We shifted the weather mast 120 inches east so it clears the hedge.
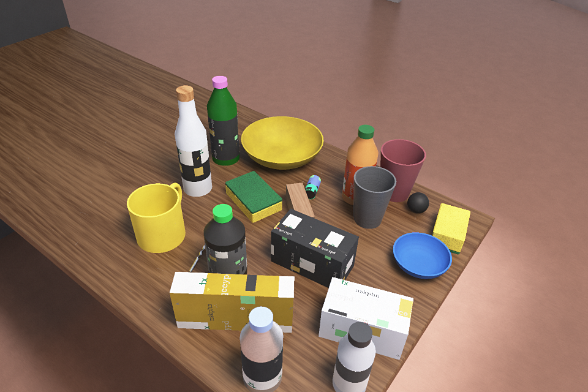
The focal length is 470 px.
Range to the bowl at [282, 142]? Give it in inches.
Around 44.4 inches.
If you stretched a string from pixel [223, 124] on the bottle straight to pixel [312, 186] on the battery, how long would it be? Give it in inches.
Around 9 inches.
